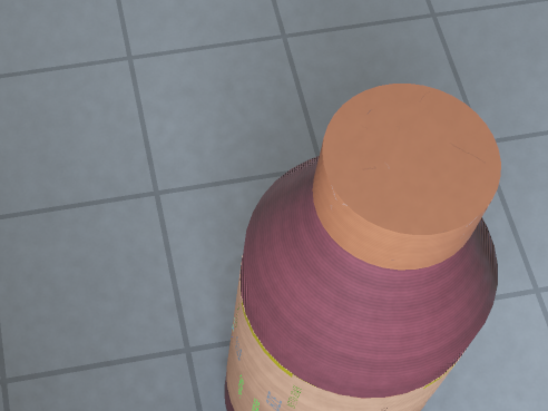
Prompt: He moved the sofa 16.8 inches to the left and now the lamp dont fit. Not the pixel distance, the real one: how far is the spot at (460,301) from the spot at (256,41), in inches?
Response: about 6.8 inches

